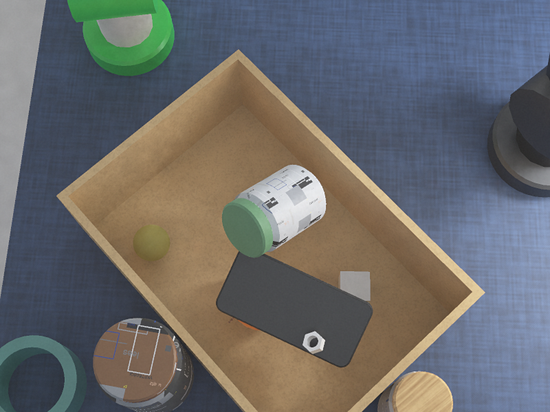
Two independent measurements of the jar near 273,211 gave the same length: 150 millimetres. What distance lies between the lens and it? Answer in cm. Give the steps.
True size ≈ 15.0 cm (your figure)
Edge pixels: (229, 240), (318, 181)
Size in pixels = √((318 − 229)² + (240 − 181)²) = 107 px
Focal length ≈ 820 px
Depth = focal length × true size ÷ size in pixels = 820 × 15.0 ÷ 107 = 115.0 cm
